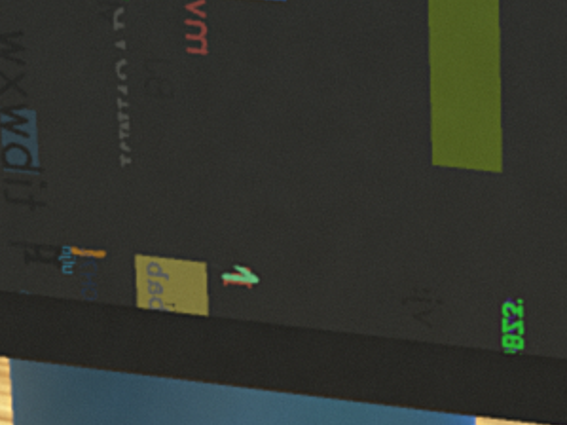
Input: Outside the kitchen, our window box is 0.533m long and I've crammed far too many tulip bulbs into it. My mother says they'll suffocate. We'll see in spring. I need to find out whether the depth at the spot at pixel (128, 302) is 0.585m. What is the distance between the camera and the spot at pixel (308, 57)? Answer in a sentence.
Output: Seen from the camera, the spot at pixel (308, 57) lies at a depth of 0.742m.
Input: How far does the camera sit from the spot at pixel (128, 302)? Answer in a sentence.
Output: Along the camera's viewing axis, the spot at pixel (128, 302) is 0.769m out.
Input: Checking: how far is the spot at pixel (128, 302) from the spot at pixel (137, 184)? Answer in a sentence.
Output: The straight-line distance between the spot at pixel (128, 302) and the spot at pixel (137, 184) is 0.02m.
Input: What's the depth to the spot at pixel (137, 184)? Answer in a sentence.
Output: The spot at pixel (137, 184) is at a depth of 0.76m.
